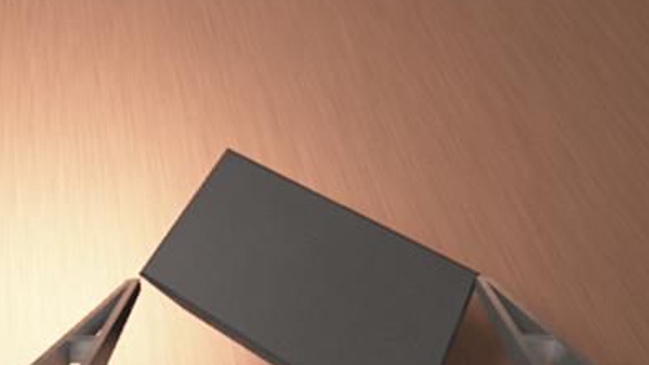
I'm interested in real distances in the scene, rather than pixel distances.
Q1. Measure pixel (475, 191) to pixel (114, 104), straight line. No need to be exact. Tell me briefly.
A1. I'd say 7 in.

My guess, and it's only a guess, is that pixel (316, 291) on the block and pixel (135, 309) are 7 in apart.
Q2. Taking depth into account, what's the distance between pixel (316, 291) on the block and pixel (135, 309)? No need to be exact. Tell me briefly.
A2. Roughly 4 in.

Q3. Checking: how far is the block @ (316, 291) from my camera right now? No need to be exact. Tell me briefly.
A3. It's roughly 6 in from the lens.

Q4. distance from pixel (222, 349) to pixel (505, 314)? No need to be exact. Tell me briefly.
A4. That's roughly 5 in.

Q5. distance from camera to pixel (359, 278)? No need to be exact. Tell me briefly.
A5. That's 6 in.

